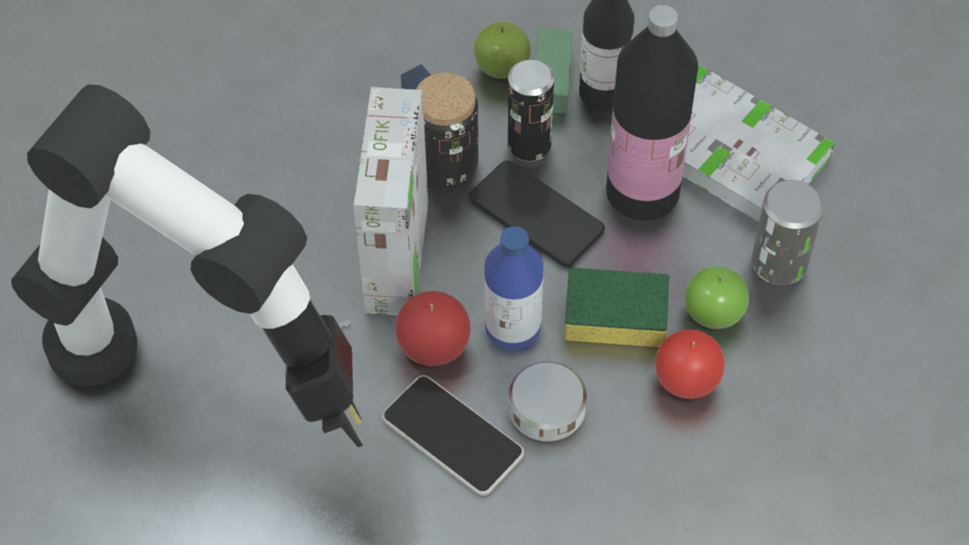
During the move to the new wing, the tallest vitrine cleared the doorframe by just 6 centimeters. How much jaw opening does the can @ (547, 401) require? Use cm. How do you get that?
Distance ~ 195.8 cm
Edges: (509, 399), (586, 403)
Span in the image = sqrt((586 - 509)**2 + (403 - 399)**2) = 77 px
Focal length ~ 1810 px
Real span = distance * span in the image / focal length = 195.8 * 77 / 1810 = 8.3 cm
